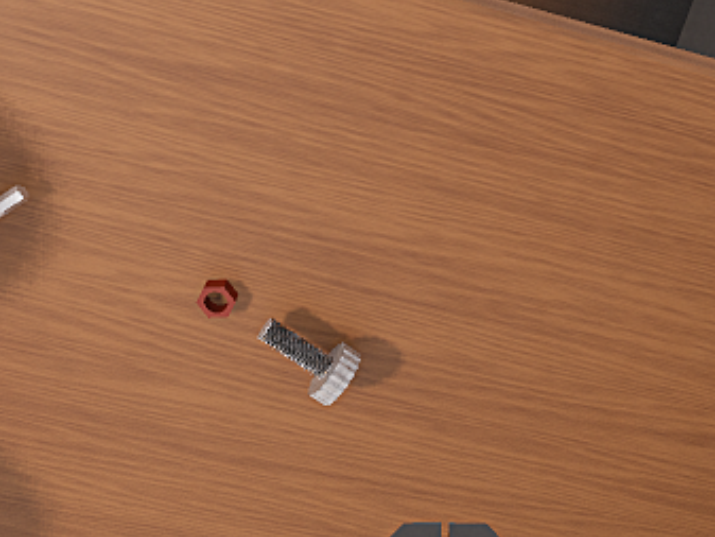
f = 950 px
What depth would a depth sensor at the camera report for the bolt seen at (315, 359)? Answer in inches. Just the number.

14.2

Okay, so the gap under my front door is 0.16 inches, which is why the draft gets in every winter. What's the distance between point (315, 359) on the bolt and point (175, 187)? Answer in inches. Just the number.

3.2

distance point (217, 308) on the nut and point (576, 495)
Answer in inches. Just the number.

6.7

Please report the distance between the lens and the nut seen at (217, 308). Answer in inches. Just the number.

14.5

